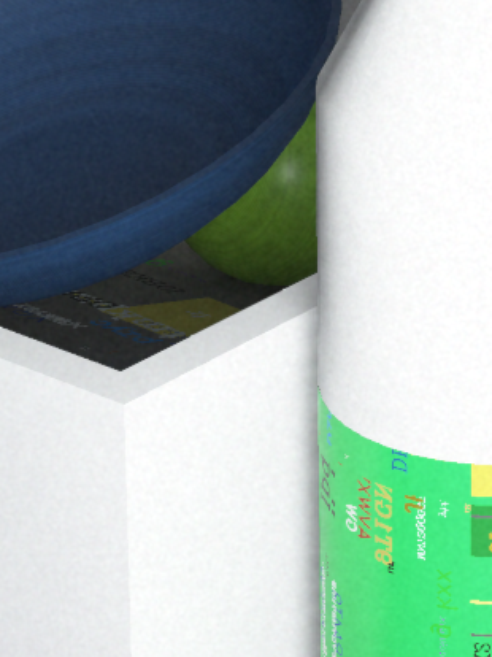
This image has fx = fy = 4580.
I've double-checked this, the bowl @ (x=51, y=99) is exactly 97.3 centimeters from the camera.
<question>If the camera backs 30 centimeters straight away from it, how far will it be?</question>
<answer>127.3 centimeters</answer>
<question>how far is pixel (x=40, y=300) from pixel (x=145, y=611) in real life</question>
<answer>around 16 centimeters</answer>
